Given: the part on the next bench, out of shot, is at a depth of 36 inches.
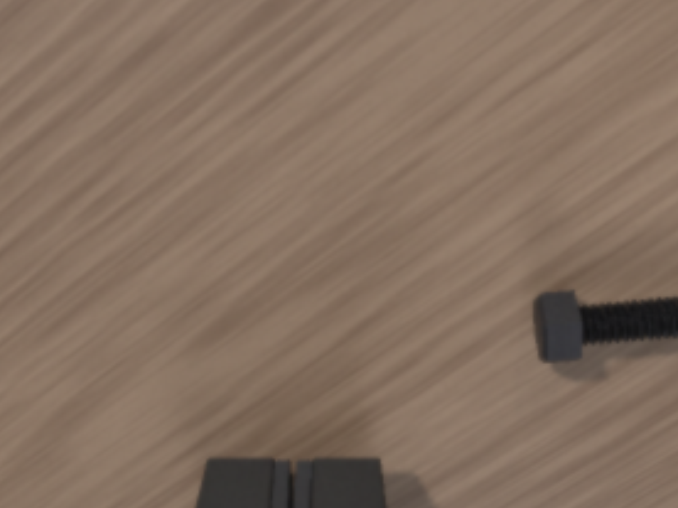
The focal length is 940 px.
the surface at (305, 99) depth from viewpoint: 5 inches
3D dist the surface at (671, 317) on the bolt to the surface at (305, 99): 2 inches
